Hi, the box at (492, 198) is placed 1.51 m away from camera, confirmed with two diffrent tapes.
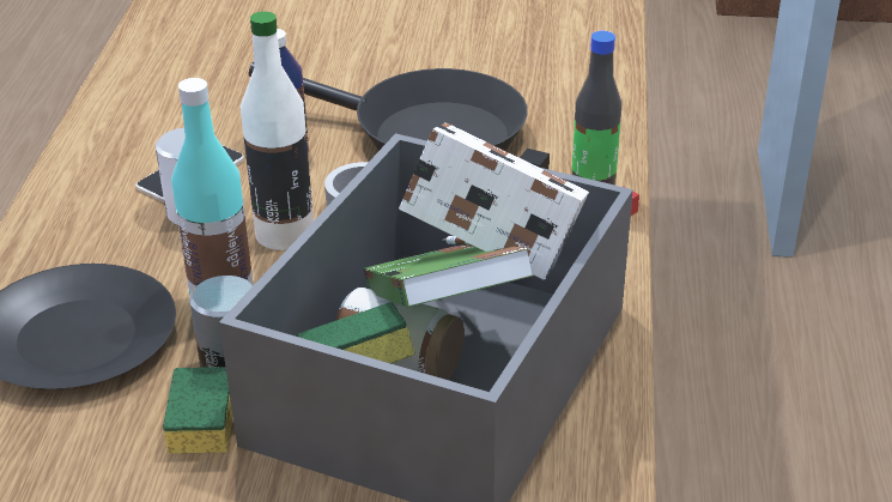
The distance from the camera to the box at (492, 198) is 1.51 m.
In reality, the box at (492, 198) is 0.1 m wide.
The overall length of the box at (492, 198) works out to 0.18 m.
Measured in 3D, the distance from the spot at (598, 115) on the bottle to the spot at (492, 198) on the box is 0.35 m.
